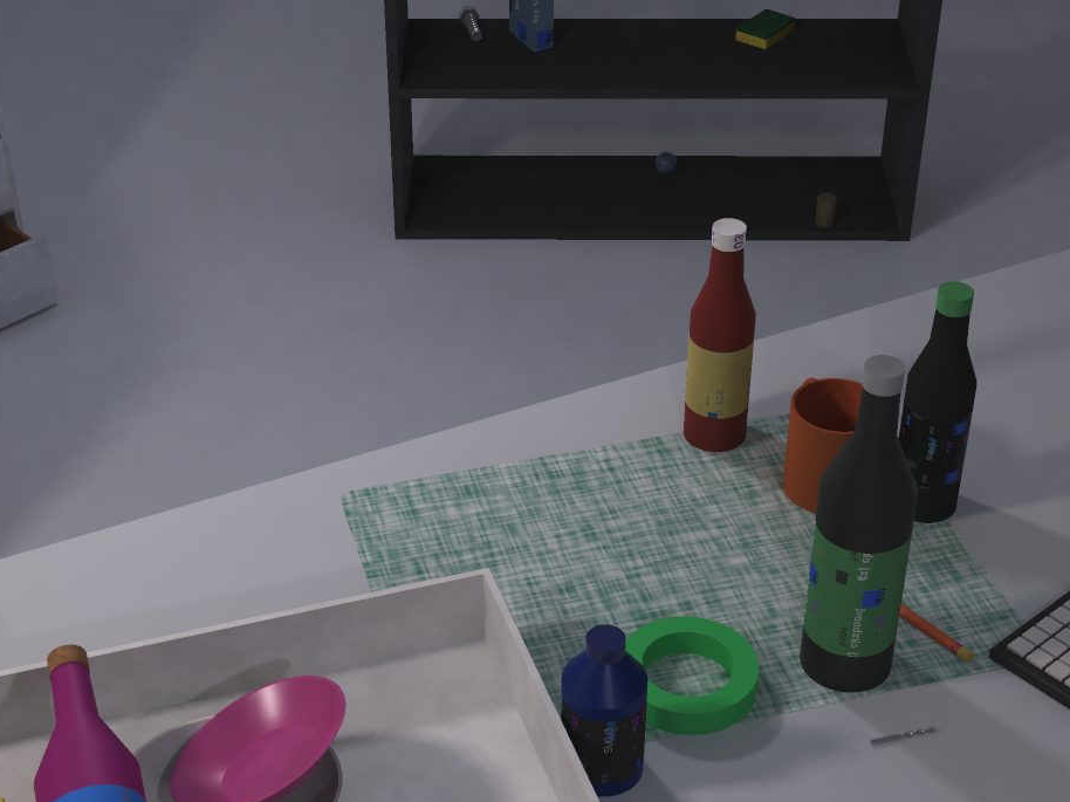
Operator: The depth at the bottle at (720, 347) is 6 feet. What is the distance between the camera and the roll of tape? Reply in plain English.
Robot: The camera sees the roll of tape at a depth of 5.5 feet.
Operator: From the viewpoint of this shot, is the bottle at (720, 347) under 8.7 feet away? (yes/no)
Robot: yes
